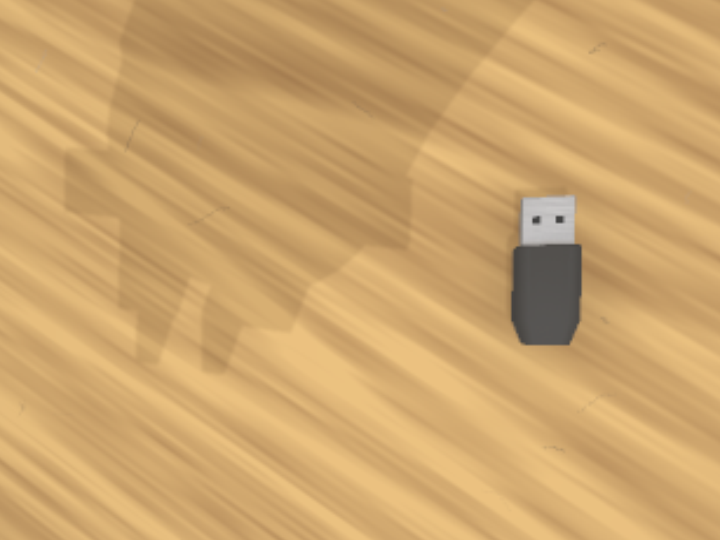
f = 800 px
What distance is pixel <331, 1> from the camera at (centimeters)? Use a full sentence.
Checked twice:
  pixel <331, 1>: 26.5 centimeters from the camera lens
The camera is separated from pixel <331, 1> by 26.5 centimeters.
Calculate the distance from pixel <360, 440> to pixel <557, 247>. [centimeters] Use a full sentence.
The vector from pixel <360, 440> to pixel <557, 247> has a length of 8 centimeters.
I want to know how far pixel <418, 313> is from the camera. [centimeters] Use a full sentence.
Pixel <418, 313> has a depth from the camera of 25.8 centimeters.
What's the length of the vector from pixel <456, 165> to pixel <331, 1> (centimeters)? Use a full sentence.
The 3D distance between pixel <456, 165> and pixel <331, 1> comes to 6.5 centimeters.
